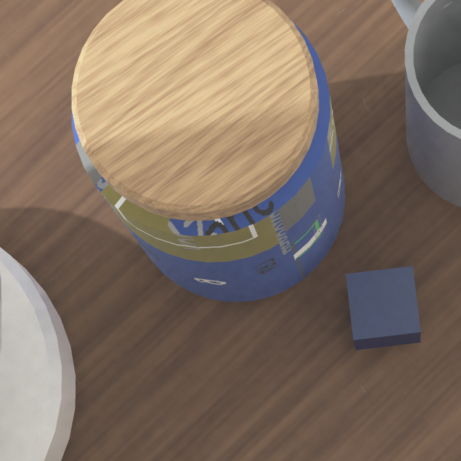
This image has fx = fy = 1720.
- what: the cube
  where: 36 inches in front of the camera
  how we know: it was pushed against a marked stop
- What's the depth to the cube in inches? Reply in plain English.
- The depth is 36 inches.
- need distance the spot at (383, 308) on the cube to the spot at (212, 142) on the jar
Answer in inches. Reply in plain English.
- It comes to 7 inches.
